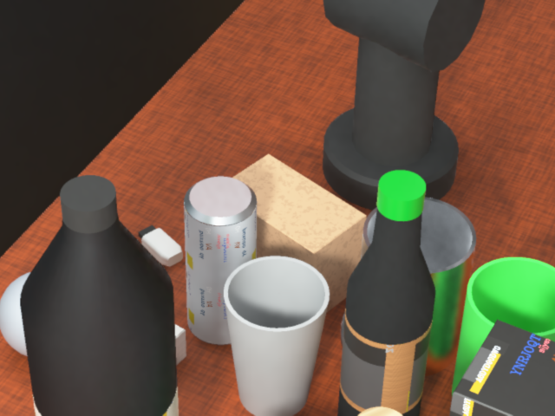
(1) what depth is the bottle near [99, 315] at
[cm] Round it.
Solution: 79 centimeters
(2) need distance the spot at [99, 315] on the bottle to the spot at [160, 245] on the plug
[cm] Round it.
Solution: 39 centimeters
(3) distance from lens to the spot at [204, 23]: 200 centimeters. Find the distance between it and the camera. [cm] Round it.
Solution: 200 centimeters
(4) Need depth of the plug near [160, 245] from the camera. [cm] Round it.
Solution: 120 centimeters
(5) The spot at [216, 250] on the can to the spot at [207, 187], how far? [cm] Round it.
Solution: 5 centimeters
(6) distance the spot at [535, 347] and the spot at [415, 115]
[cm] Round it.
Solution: 38 centimeters
